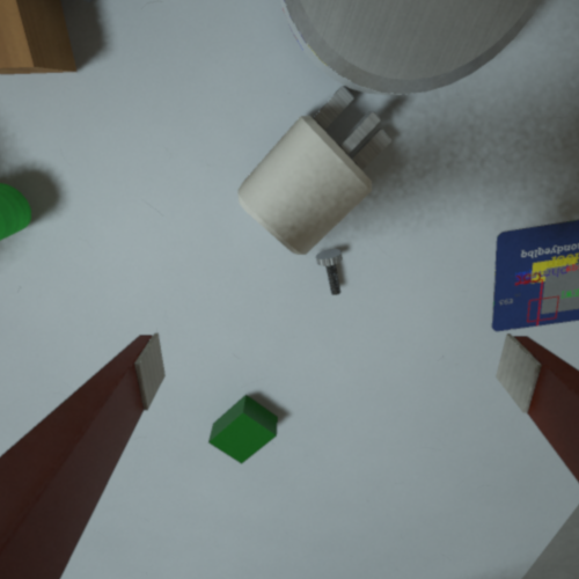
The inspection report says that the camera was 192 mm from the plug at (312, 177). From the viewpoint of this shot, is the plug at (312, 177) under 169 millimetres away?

No

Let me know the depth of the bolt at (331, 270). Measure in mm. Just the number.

251

